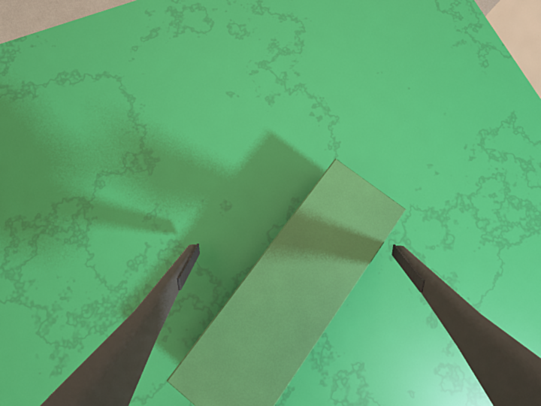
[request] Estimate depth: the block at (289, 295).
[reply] 14.2 cm.
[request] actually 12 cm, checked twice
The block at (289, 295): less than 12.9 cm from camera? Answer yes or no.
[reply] Yes.
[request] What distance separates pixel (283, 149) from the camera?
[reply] 16.2 cm.
